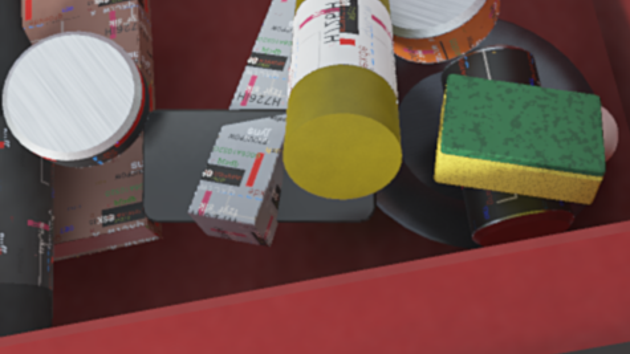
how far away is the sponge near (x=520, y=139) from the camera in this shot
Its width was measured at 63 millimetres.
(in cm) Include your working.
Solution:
Actual size = 6.3 cm (given)
Endpoints: (515, 193), (531, 87)
Size in the image = sqrt((531 - 515)**2 + (193 - 87)**2) = 107 px
Focal length ~ 840 px
Distance from the camera = focal length * actual size / size in the image = 840 * 6.3 / 107 = 49.5 cm
